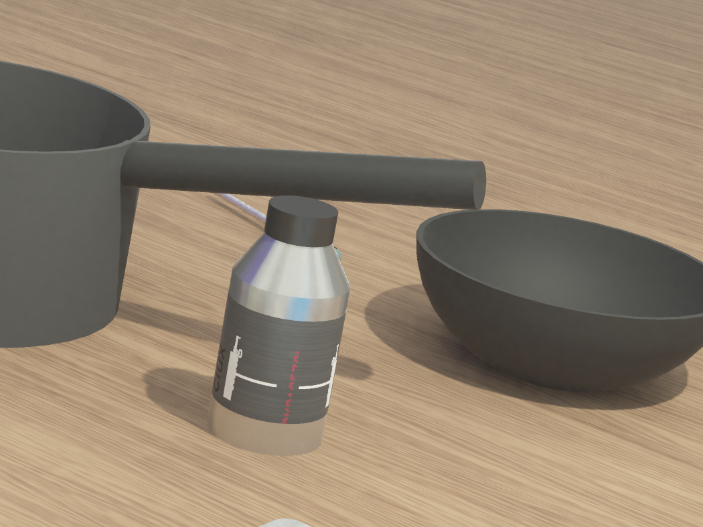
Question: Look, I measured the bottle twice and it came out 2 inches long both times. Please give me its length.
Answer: 2 inches

